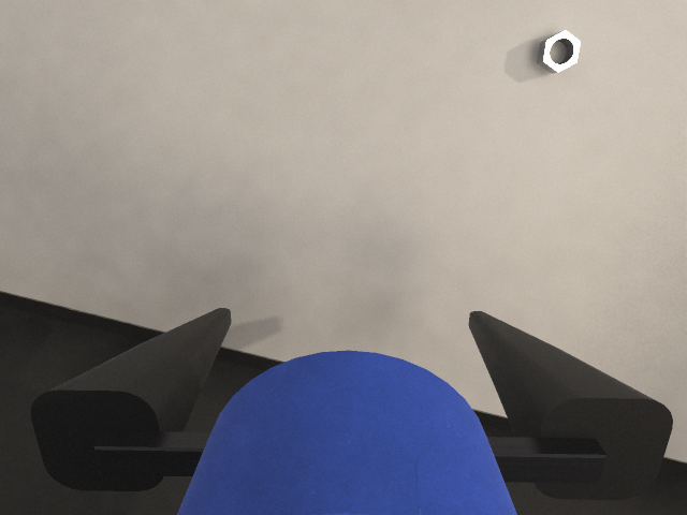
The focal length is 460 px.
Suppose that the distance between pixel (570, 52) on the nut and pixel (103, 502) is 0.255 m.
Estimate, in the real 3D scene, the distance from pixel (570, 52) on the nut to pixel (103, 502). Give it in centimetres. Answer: 25.5 cm
